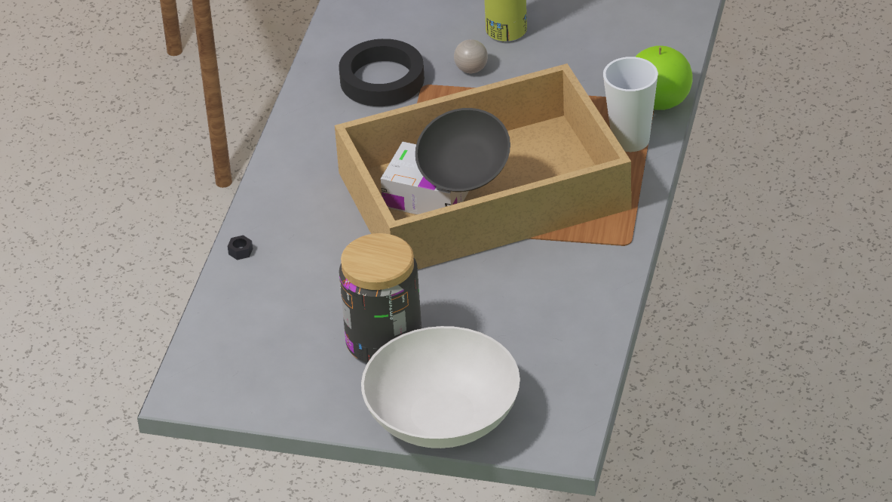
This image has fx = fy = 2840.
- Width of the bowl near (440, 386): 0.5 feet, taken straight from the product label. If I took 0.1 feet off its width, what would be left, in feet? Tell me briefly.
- That comes to 0.4 feet.
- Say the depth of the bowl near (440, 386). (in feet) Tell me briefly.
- That's 9.2 feet.
